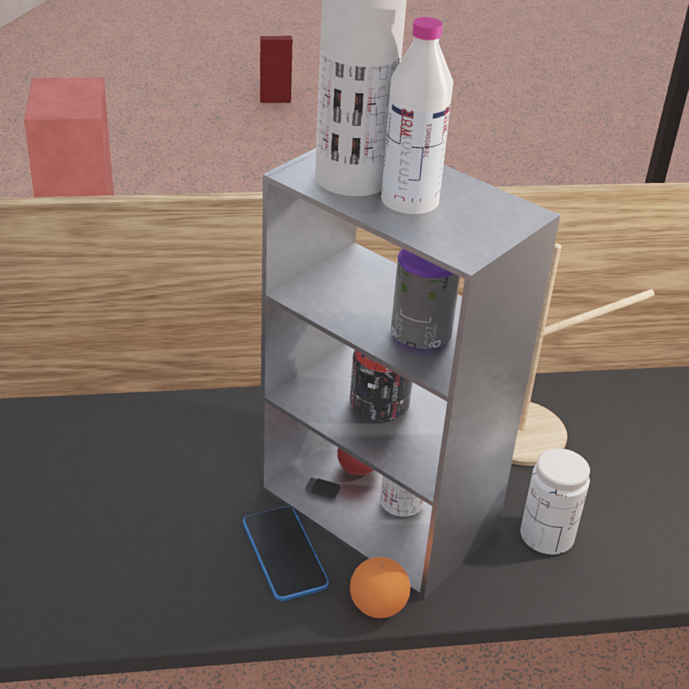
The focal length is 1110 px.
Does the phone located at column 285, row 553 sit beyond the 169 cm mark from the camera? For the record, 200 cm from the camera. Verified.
yes
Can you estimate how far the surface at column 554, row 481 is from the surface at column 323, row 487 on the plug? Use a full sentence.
The segment joining the surface at column 323, row 487 on the plug and the surface at column 554, row 481 has a length of 44.8 cm.
